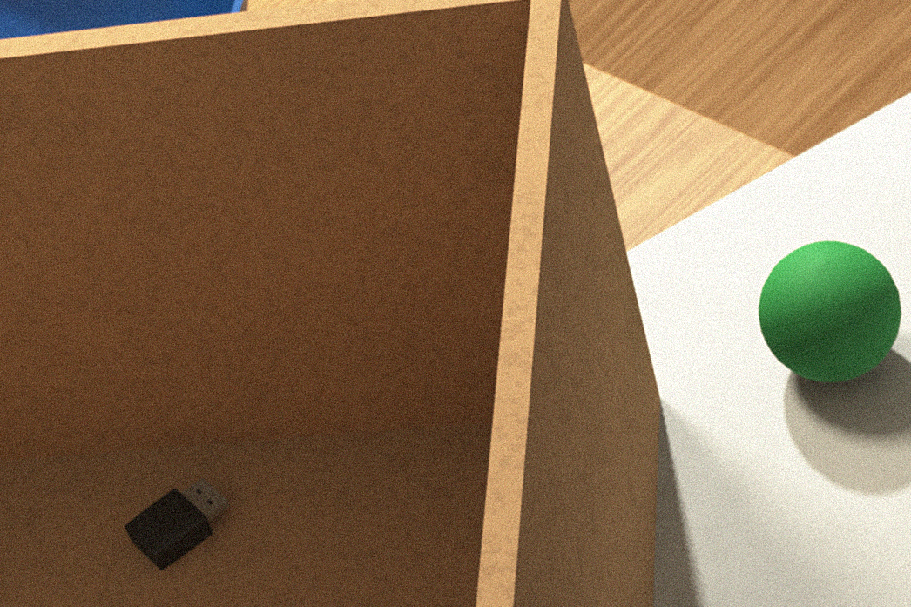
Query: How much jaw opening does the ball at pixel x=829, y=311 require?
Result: 42mm wide.
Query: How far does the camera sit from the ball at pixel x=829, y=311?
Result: I'd say 792mm.
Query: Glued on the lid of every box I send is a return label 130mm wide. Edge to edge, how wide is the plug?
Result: 19mm or so.
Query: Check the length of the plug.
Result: close to 31mm
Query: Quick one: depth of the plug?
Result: I'd say 825mm.
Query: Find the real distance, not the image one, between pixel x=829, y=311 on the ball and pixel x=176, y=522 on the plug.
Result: Around 208mm.
